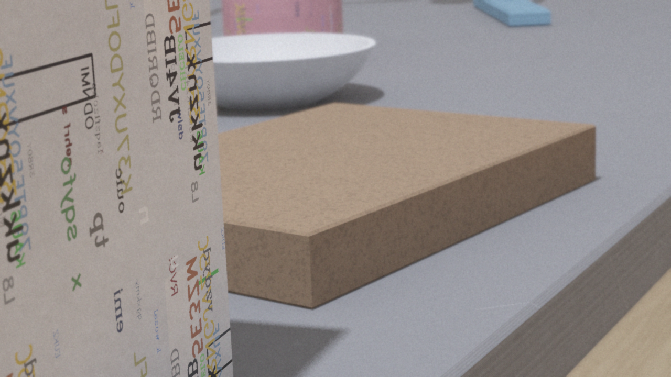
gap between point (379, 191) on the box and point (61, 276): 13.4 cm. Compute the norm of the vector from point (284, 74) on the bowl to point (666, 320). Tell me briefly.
It comes to 157.2 cm.
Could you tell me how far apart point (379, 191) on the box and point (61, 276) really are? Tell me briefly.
Based on your figure, 13.4 cm.
